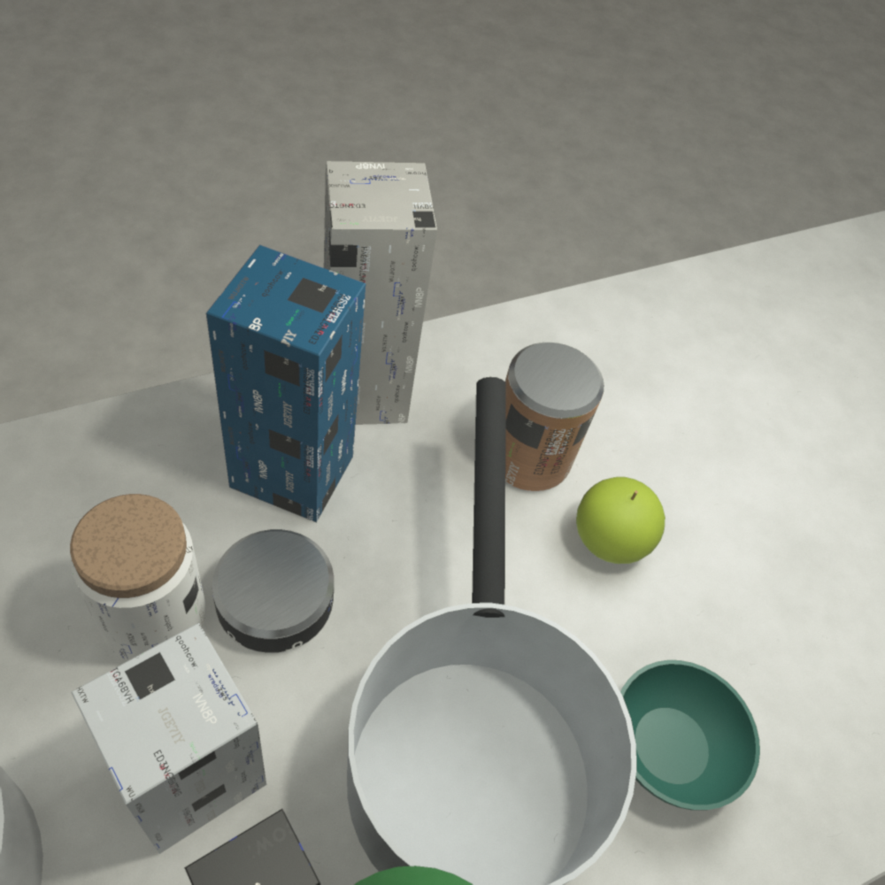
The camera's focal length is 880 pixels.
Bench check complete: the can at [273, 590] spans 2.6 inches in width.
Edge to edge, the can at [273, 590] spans 2.6 inches.
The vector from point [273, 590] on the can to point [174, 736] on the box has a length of 5.1 inches.
